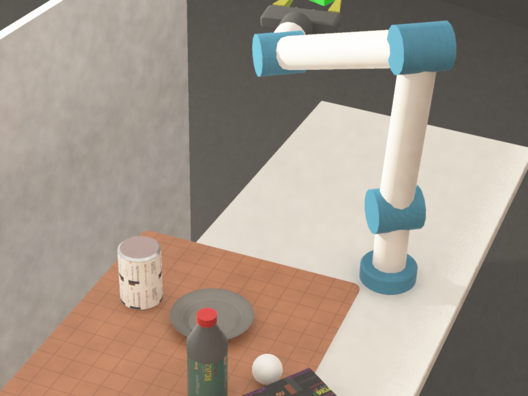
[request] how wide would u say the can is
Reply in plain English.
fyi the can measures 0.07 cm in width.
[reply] Roughly 0.07 m. The 0.07 cm figure must have the wrong number or unit.
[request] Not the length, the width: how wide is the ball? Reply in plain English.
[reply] It's about 0.05 m across.
